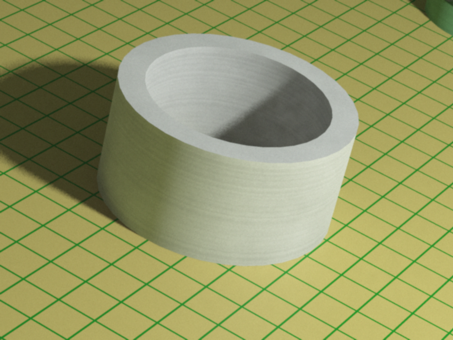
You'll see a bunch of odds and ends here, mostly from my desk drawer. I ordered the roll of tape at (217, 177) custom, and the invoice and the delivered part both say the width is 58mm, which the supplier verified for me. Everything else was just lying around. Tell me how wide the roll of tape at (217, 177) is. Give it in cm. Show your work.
Physical size ≈ 5.8 cm (given)
So the width is 5.8 cm.
